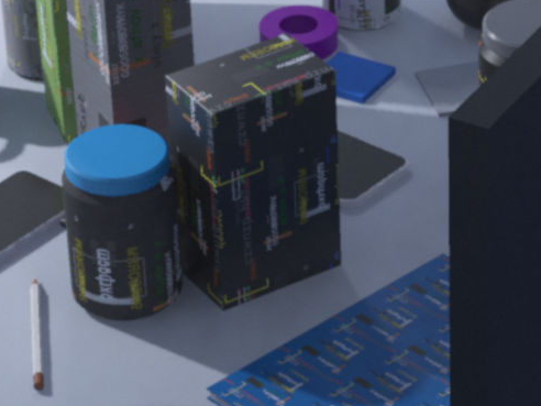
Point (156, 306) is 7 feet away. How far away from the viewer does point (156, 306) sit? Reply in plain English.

Point (156, 306) sits 7 feet from the camera.

